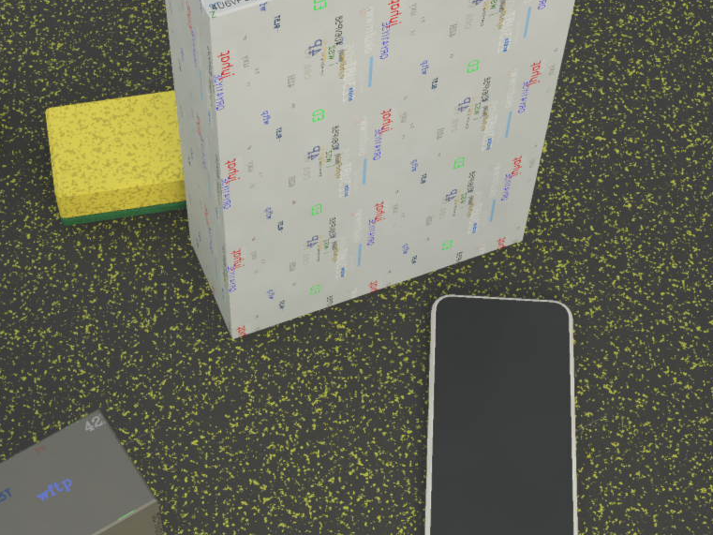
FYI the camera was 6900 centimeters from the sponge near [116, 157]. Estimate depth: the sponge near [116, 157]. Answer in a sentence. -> Roughly 81.1 centimeters. The 6900 centimeters figure must have the wrong number or unit.
